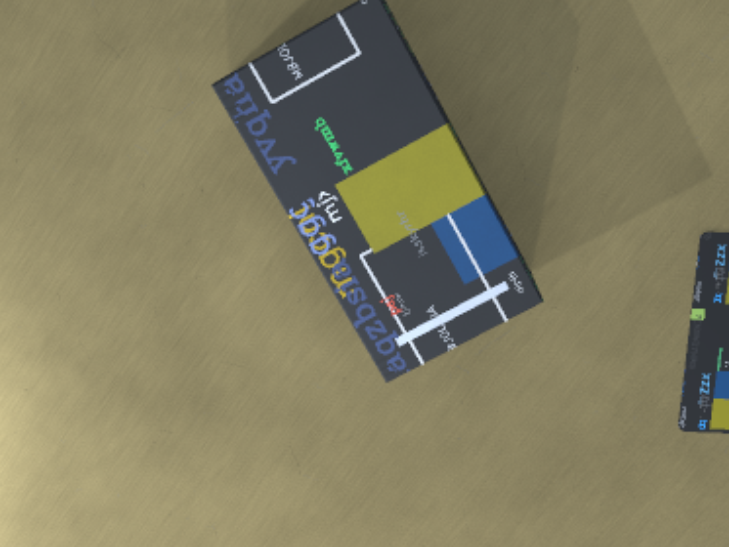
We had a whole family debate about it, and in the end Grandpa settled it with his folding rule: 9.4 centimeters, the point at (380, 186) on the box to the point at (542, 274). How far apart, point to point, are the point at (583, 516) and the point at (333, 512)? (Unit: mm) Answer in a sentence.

It comes to 113mm.

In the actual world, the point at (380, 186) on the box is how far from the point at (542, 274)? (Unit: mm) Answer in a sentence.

I get 94mm.

